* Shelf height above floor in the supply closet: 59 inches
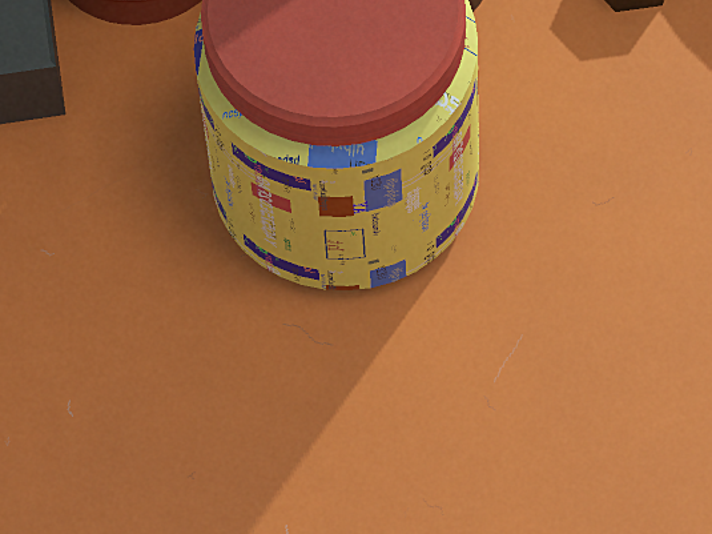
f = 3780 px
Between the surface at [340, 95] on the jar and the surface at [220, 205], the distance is 3.8 inches.
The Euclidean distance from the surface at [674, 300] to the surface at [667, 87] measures 2.9 inches.
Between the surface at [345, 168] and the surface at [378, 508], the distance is 4.2 inches.
